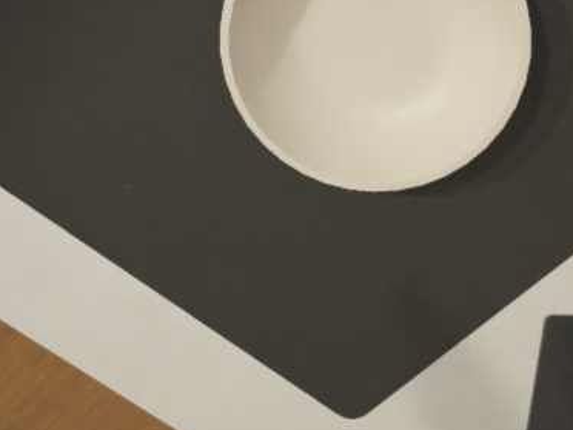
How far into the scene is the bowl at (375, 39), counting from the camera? About 9.9 in
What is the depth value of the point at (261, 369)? About 13.9 in
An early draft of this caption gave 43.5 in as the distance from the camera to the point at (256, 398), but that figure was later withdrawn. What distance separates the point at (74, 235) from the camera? About 12.8 in
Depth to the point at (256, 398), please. About 14.3 in
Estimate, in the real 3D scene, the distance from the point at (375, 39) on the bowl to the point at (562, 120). About 3.3 in
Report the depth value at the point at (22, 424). About 68.4 in
